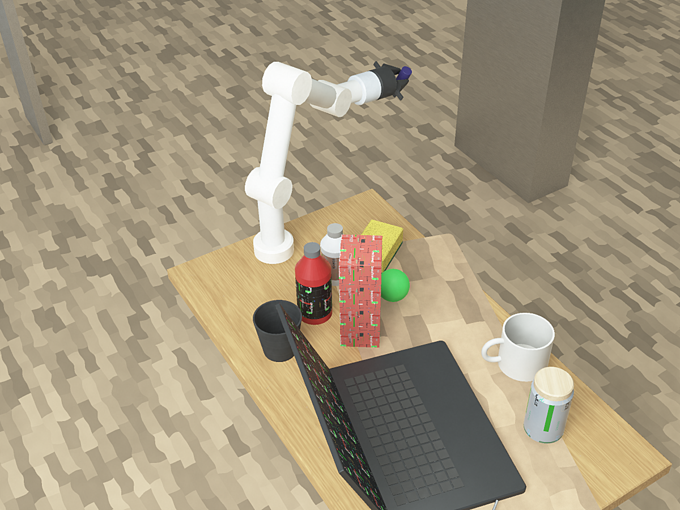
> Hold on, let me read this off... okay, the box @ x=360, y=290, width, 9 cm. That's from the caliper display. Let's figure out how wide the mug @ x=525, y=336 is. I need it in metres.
about 0.13 m
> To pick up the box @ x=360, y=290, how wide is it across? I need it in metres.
0.09 m
